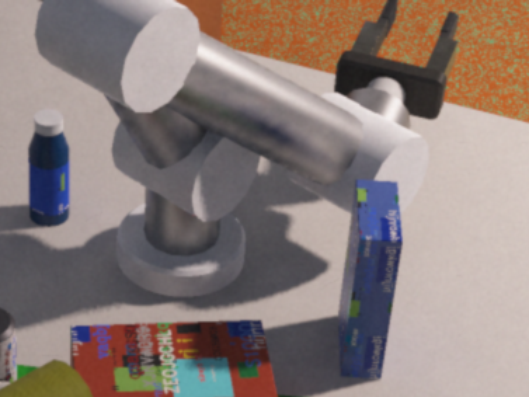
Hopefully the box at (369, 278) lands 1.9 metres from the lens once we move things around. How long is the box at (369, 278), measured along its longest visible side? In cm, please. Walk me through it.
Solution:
Depth ≈ 168.1 cm
Edges: (357, 377), (383, 181)
Size in the image = √((383 - 357)² + (377 - 181)²) = 198 px
Focal length ≈ 1770 px
Actual size = depth · size in the image / focal length = 168.1 · 198 / 1770 = 18.8 cm
